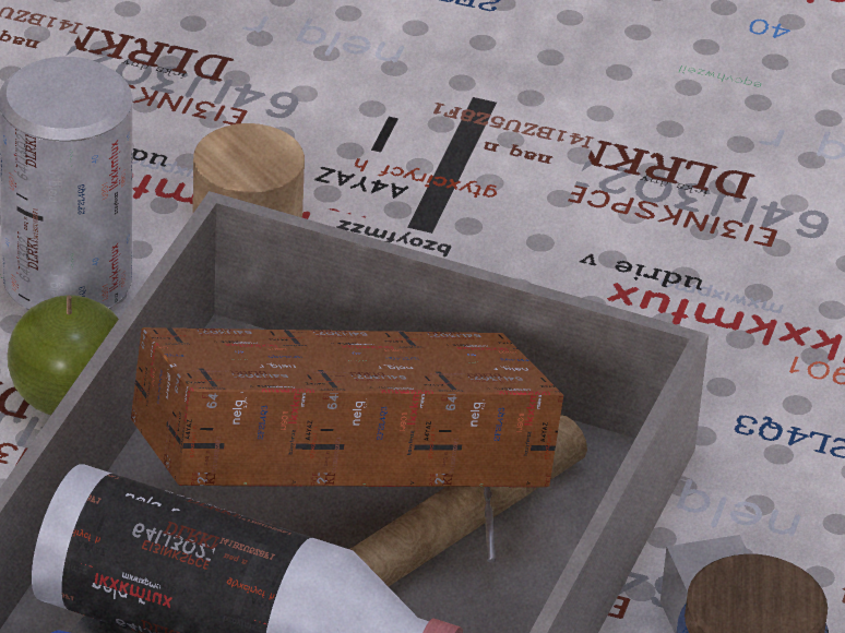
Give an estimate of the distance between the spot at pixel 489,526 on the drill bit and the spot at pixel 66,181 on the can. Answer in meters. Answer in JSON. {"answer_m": 0.27}
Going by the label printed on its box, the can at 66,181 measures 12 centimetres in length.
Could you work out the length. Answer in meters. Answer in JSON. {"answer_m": 0.12}
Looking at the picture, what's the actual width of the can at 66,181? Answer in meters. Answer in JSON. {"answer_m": 0.06}
